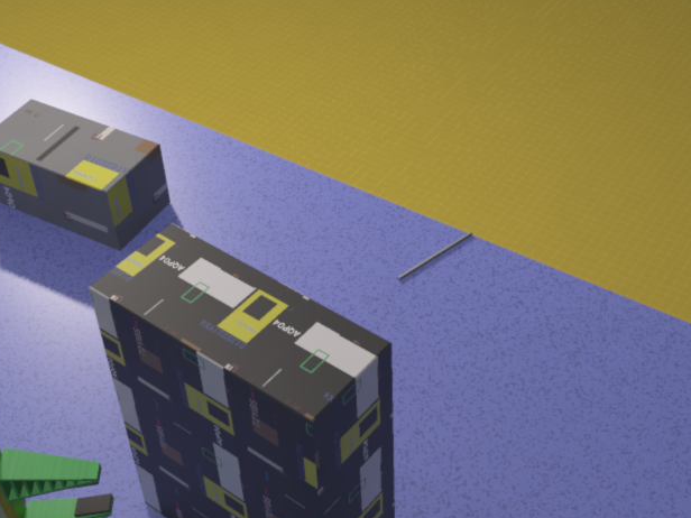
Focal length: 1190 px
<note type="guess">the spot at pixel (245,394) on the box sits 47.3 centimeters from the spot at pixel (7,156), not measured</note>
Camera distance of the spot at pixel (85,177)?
95.9 centimeters or so.
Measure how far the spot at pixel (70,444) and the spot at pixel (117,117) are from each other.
Roughly 38.5 centimeters.
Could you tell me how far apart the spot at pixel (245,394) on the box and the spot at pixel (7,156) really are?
Around 46 centimeters, point to point.
